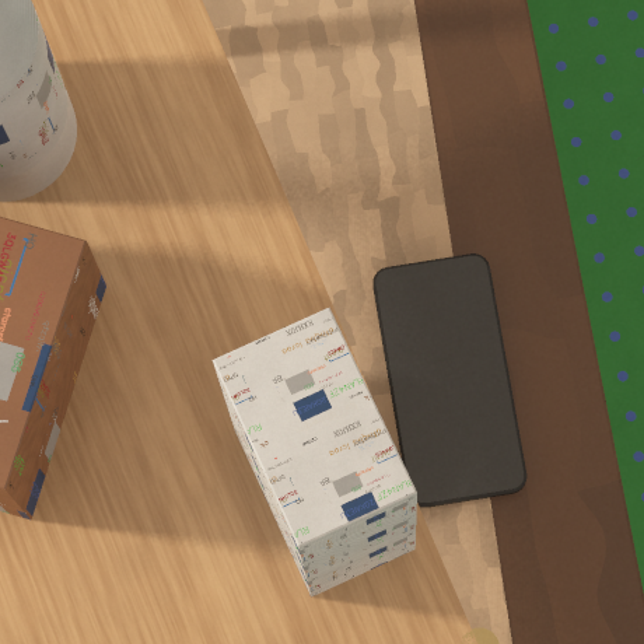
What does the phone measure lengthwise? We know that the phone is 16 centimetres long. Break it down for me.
True size ≈ 16.0 cm (given)
So the length is 16.0 cm.
